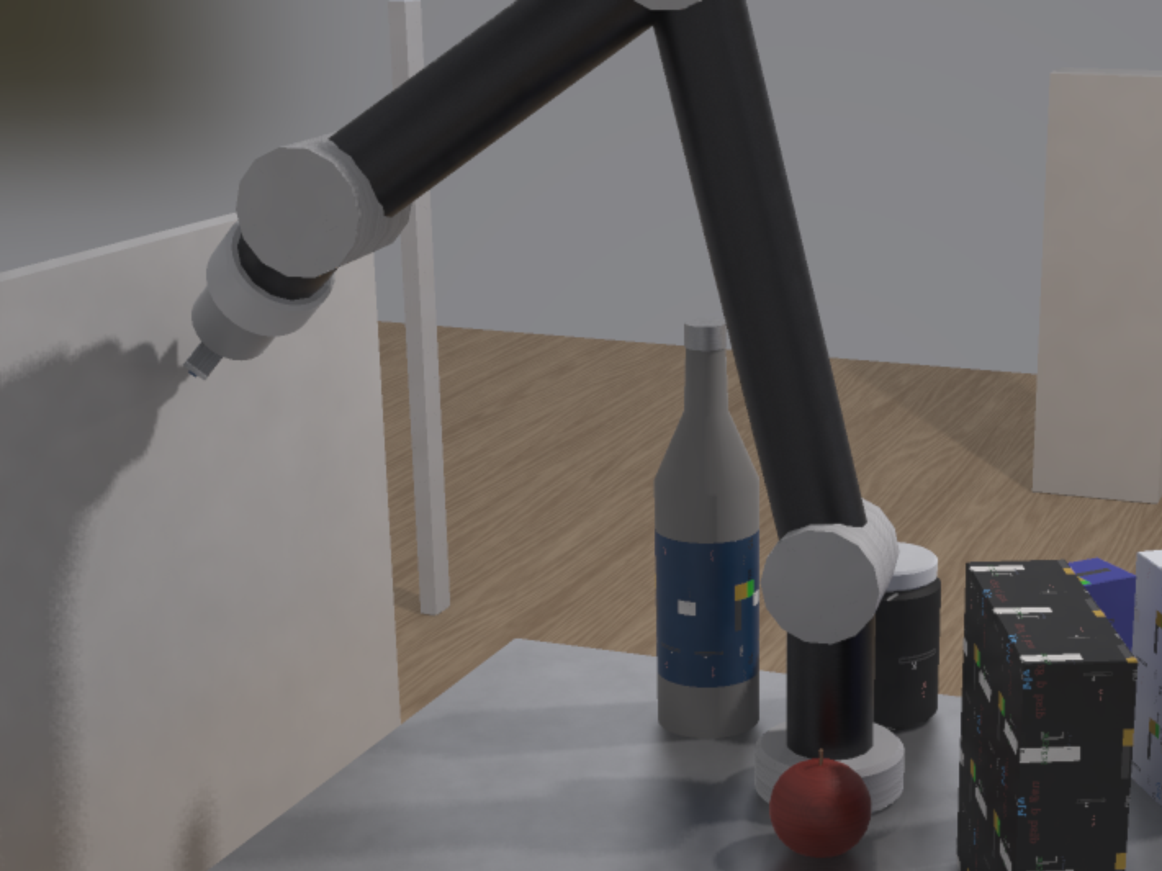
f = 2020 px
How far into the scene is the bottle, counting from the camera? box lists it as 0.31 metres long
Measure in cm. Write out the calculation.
Real size: about 31.0 cm (as stated)
Endpoints: (707, 318), (707, 737)
Apparent size = 737 - 318 = 419 px
Distance = focal length * real size / apparent size = 2020 * 31.0 / 419 = 149.5 cm
